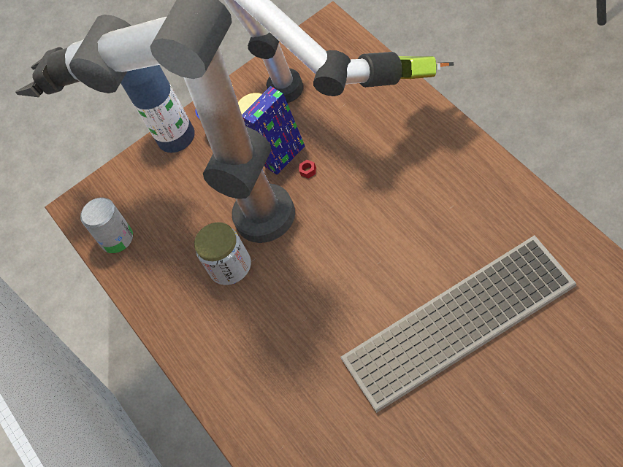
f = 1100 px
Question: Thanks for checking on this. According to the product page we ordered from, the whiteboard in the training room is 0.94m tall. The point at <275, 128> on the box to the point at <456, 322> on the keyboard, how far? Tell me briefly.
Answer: roughly 0.55m

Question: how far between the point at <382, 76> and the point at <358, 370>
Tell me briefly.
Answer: About 0.56m apart.

